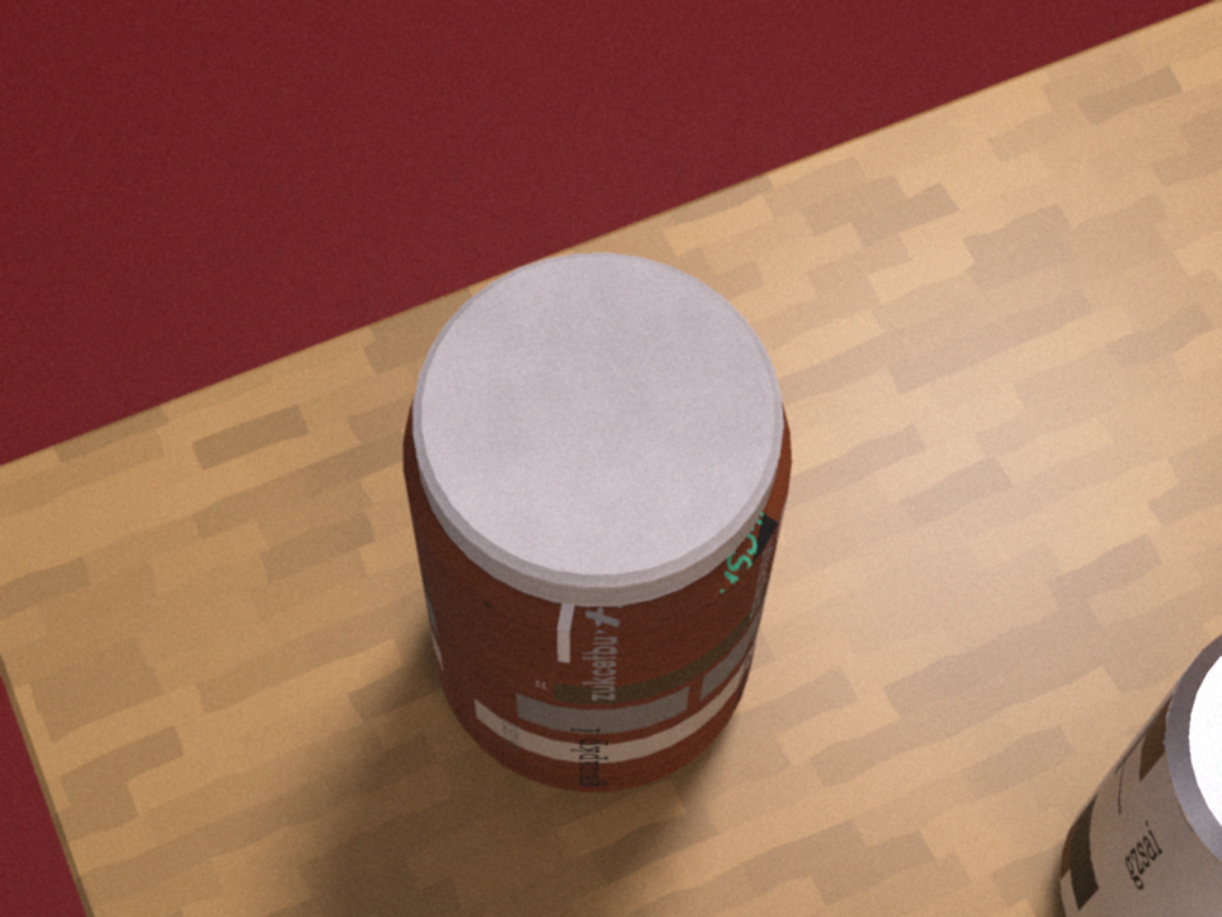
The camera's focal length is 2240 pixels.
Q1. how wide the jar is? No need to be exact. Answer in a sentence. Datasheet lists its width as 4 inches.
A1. It's 4 inches, as stated.

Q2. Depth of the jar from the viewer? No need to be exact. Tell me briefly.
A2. Depth: 23 inches.

